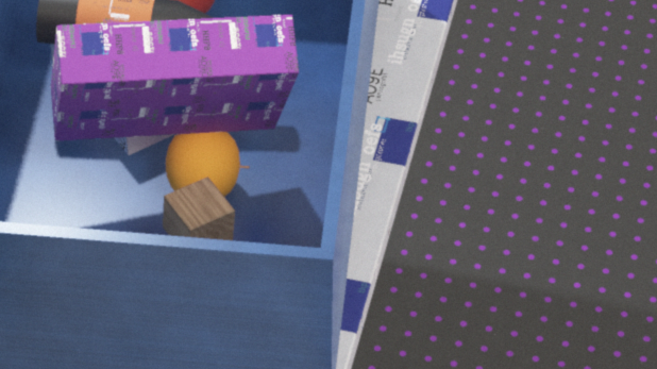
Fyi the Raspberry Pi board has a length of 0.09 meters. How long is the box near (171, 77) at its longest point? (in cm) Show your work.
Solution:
Distance ≈ 178.4 cm
Opposite edges: (51, 83), (298, 70)
Span in the image = √((298 − 51)² + (83 − 70)²) = 247 px
Focal length ≈ 1960 px
Real span = distance × span in the image / focal length = 178.4 × 247 / 1960 = 22.5 cm
